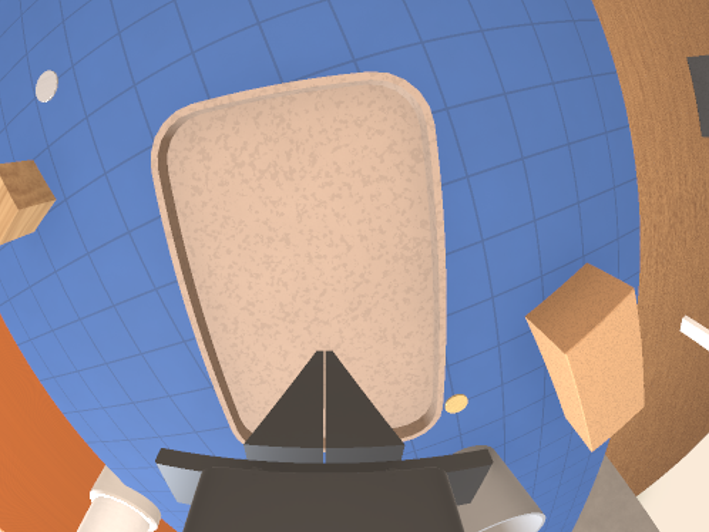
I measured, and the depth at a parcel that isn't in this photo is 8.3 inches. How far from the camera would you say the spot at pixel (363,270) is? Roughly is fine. roughly 8 inches
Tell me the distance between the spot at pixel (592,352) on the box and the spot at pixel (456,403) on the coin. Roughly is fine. roughly 4 inches
